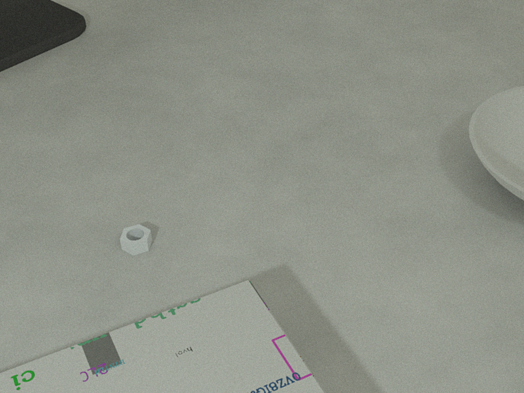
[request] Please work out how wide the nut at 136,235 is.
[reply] 0.018 m
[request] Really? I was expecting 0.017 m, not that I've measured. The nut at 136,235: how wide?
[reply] 0.018 m
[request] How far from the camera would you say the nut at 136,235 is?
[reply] 0.431 m
